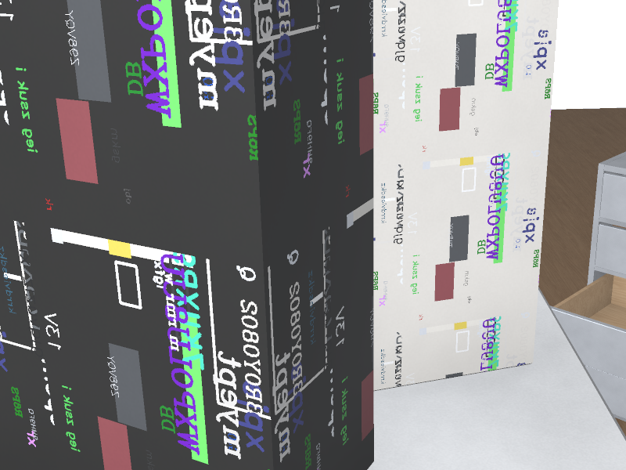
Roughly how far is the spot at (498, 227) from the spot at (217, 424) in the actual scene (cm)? About 13 centimeters, straight-line.
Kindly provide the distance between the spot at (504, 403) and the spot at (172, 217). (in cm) Roughly 15.1 centimeters.
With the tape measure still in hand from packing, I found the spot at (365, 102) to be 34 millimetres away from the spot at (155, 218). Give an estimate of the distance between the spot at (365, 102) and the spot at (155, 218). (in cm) I get 3.4 centimeters.
